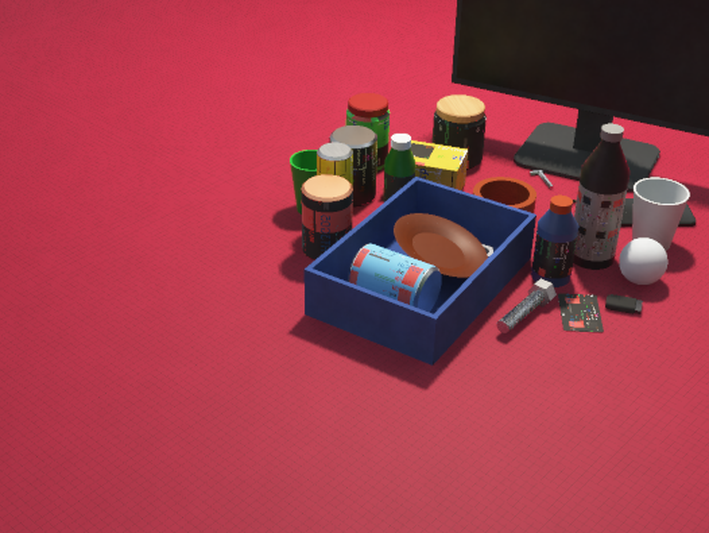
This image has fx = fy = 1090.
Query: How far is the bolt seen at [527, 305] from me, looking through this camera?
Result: 1.48 m.
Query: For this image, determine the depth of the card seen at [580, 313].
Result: 1.5 m.
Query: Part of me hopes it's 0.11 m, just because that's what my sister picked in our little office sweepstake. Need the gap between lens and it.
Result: 1.5 m.
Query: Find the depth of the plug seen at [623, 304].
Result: 1.5 m.
